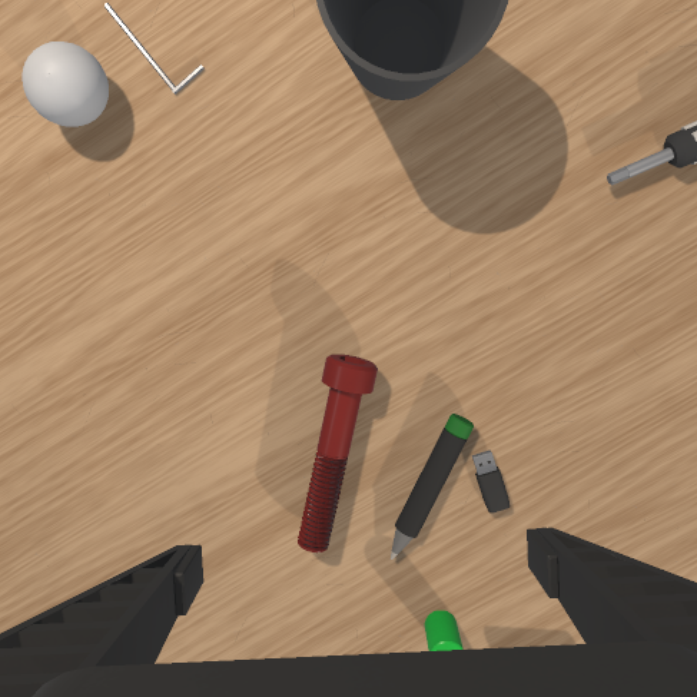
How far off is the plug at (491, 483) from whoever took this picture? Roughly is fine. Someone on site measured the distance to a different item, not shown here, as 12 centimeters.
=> 38 centimeters
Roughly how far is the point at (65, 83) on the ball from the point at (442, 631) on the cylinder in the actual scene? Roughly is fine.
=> 38 centimeters
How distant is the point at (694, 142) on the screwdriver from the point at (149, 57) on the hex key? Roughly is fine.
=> 30 centimeters
